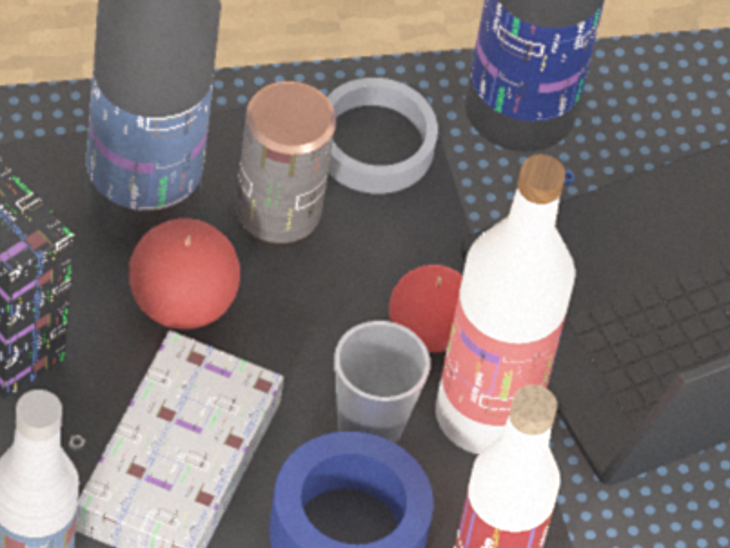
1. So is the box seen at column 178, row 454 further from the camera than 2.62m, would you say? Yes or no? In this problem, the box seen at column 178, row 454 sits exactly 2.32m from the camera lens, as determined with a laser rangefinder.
No.
